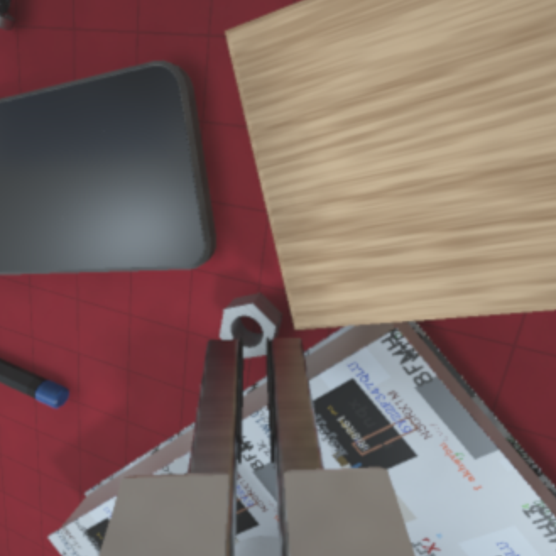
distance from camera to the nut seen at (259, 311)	125 mm
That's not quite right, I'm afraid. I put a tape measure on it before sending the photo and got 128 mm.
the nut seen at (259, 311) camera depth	128 mm
